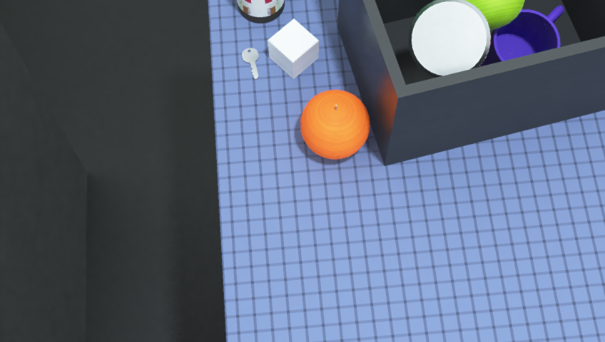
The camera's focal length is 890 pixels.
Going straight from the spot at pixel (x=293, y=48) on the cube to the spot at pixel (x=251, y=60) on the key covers 2.6 inches.
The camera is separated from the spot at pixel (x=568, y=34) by 43.9 inches.
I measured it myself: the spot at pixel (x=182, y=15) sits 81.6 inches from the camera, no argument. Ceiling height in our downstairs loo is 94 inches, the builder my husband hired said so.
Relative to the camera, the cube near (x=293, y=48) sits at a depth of 43.5 inches.
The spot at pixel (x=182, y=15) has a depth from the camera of 81.6 inches.
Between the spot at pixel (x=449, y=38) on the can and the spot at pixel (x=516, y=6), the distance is 3.7 inches.
